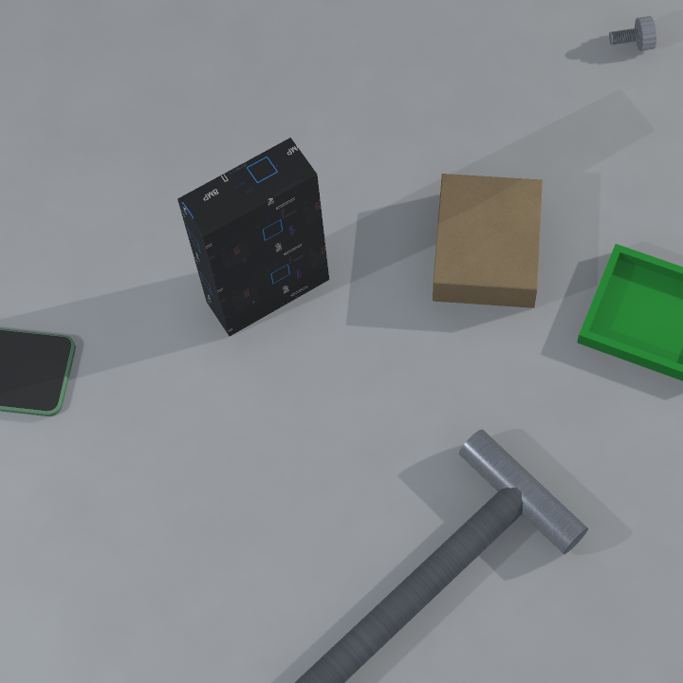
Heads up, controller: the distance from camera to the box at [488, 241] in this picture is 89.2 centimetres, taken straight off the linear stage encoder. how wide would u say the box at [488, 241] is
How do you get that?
Distance ≈ 89.2 cm (from the question)
Opposite edges: (436, 237), (539, 244)
Apparent size = √((539 - 436)² + (244 - 237)²) = 103 px
Focal length ≈ 1520 px
True size = distance · apparent size / focal length = 89.2 · 103 / 1520 = 6.0 cm
